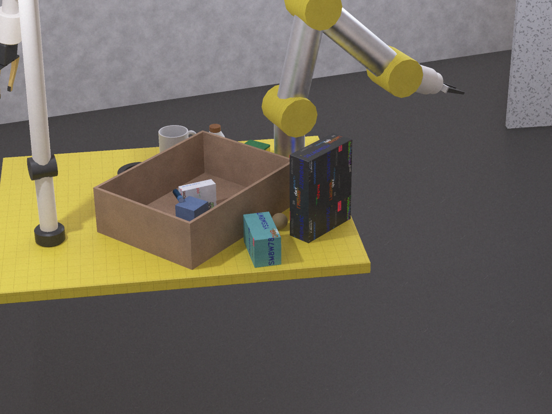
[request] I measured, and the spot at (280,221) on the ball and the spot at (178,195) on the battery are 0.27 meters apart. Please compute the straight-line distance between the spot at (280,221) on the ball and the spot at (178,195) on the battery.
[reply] 0.27 meters
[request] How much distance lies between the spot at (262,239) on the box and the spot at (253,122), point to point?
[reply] 3.17 meters
